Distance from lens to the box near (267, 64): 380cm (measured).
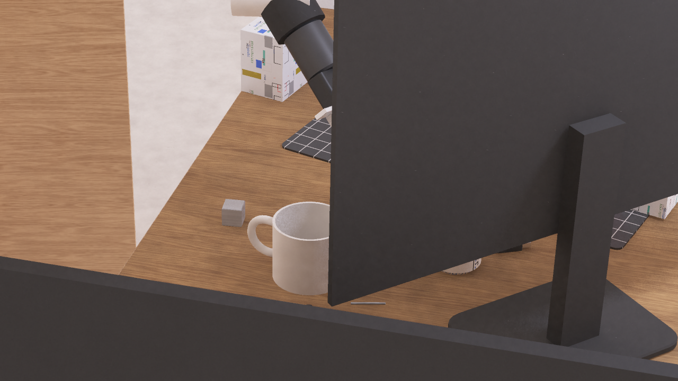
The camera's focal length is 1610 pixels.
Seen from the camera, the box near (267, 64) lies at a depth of 380cm.
